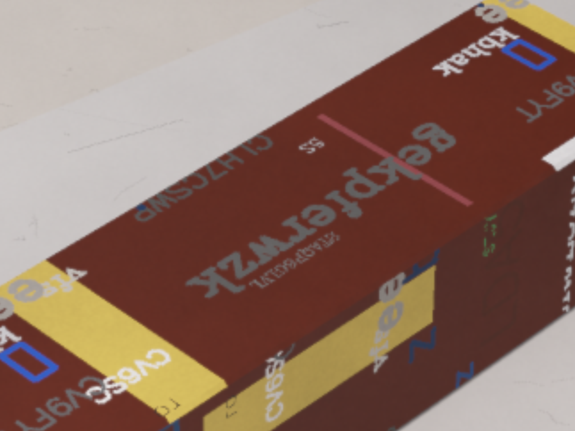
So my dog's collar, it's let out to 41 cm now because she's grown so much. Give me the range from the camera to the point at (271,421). roughly 47 cm
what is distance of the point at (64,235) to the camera roughly 54.2 cm
